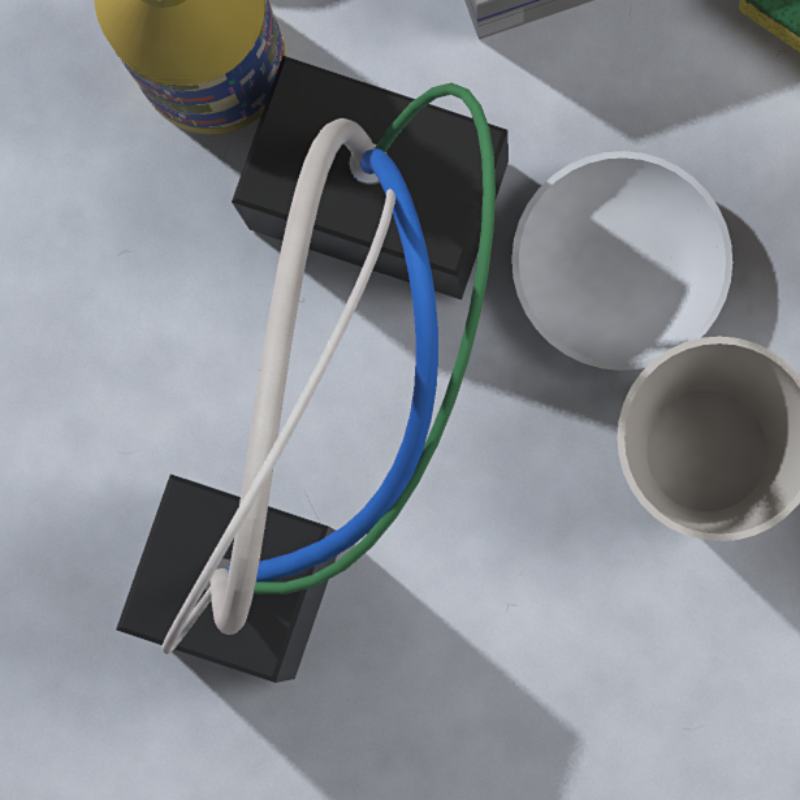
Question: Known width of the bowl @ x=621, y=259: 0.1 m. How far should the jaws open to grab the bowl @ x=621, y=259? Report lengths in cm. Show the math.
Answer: Real size = 10.0 cm, as given
No estimate is needed, so the answer is 10.0 cm.
